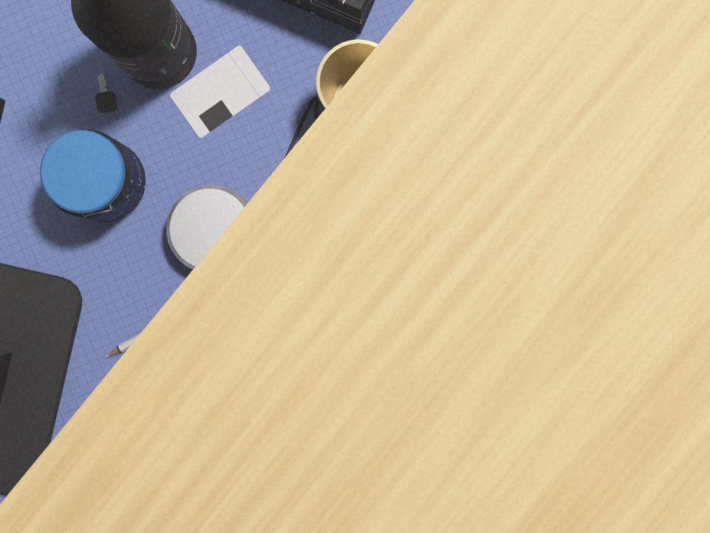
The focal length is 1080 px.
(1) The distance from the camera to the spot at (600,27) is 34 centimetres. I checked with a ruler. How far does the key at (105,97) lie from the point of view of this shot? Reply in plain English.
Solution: The scene depth at the key at (105,97) is 94 centimetres.
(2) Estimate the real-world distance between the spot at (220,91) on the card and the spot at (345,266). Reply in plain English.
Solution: The segment joining the spot at (220,91) on the card and the spot at (345,266) has a length of 63 centimetres.
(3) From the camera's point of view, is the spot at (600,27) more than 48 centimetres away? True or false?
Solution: false
